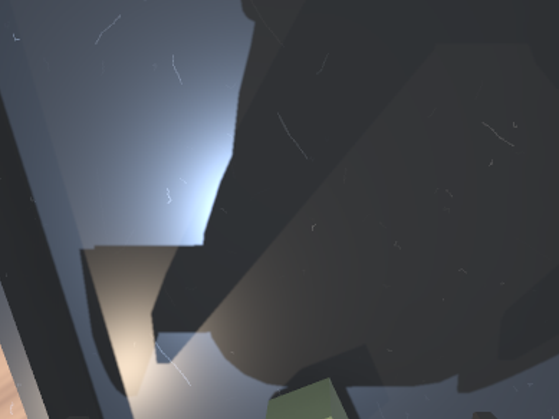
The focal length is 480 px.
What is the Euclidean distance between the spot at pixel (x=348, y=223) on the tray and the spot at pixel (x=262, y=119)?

3.4 centimeters.

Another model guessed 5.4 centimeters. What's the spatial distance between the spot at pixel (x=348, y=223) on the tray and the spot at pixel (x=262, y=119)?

3.4 centimeters.

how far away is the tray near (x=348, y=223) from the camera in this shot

12.7 centimeters.

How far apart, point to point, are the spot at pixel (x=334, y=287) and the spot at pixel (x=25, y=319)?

7.7 centimeters.

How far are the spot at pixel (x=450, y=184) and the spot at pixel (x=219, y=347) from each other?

7.8 centimeters.

